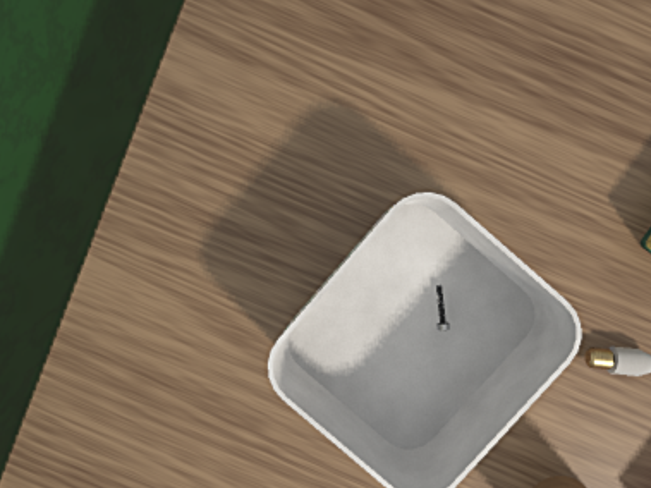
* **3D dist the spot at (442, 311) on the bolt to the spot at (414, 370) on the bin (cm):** 4
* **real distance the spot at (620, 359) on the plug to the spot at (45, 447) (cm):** 35.3
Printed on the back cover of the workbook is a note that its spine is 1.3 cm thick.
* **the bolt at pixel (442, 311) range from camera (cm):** 31.4
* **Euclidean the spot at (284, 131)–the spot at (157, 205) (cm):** 8.9
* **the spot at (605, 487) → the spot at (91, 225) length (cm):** 51.1
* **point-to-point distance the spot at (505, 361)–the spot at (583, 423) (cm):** 6.4
